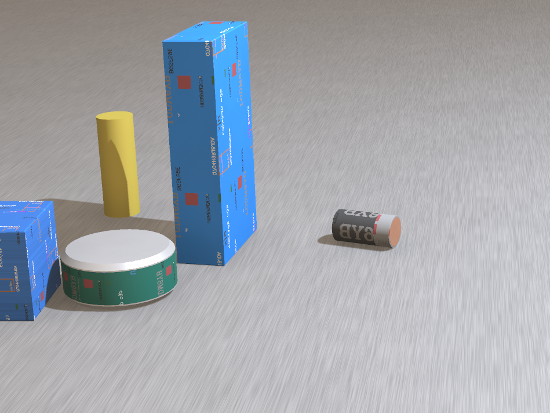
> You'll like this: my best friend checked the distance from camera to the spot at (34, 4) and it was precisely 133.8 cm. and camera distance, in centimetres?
133.8 cm
